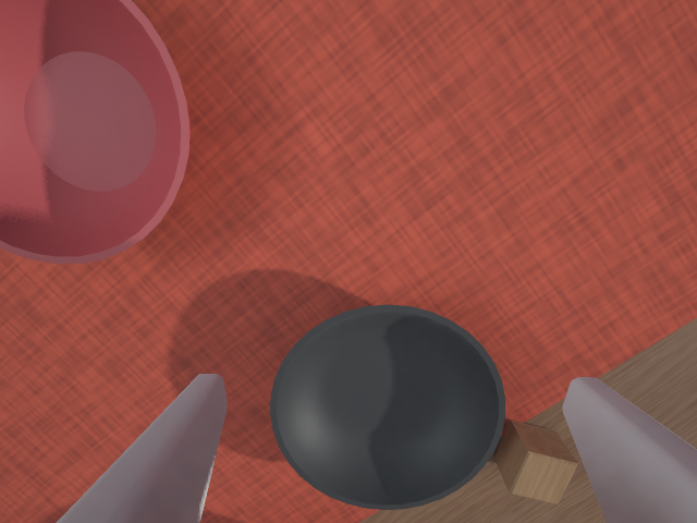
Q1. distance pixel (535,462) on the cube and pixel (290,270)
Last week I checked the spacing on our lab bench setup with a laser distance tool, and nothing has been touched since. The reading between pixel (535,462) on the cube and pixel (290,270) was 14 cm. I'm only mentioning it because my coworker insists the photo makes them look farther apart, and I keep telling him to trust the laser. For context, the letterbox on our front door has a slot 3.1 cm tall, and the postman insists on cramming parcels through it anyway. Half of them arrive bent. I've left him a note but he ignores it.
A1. 14 cm

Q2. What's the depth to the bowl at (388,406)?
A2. 20.3 cm

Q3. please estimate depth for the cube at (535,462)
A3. 18.6 cm

